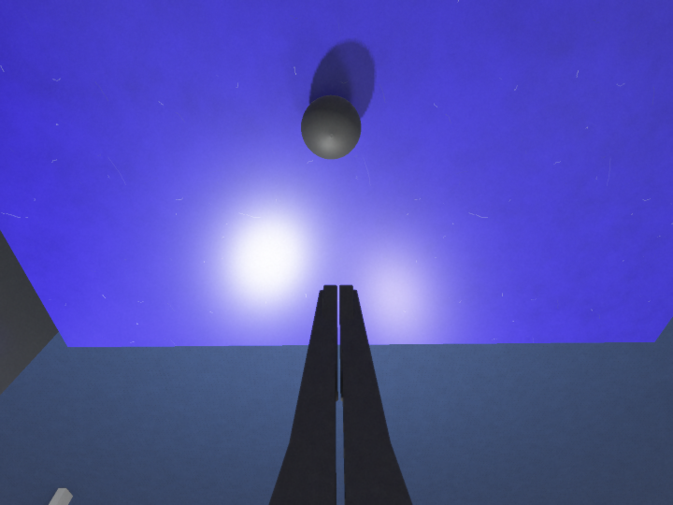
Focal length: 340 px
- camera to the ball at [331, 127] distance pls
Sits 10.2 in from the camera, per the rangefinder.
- 10.2 in
